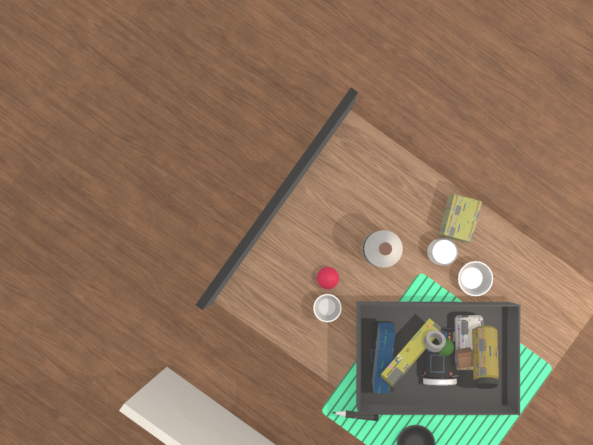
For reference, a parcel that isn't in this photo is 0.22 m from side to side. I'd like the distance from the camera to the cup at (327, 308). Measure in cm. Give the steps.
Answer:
True size ≈ 6.9 cm
Edge pixels: (313, 308), (341, 308)
Size in the image = 341 - 313 = 28 px
Focal length ≈ 1720 px
Depth = focal length * true size / size in the image = 1720 * 6.9 / 28 = 423.9 cm
